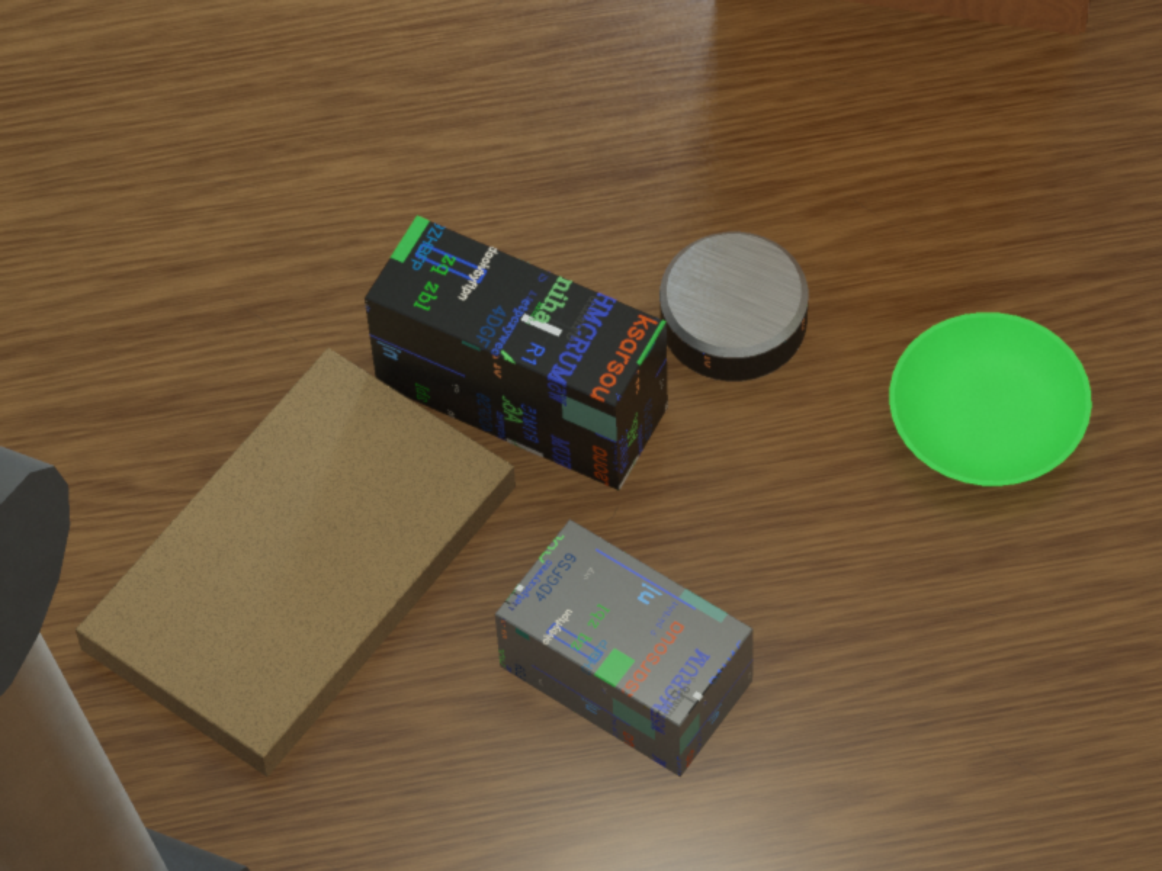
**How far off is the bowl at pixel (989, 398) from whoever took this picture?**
Looks like 2.36m.

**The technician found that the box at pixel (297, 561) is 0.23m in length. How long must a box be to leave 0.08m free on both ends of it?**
That comes to 0.39m.

